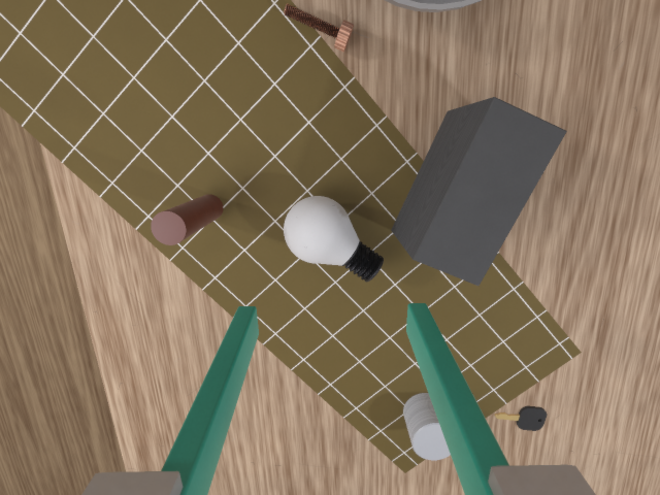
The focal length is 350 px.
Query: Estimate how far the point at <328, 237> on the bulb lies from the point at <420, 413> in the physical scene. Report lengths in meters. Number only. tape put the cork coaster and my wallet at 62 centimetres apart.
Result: 0.201
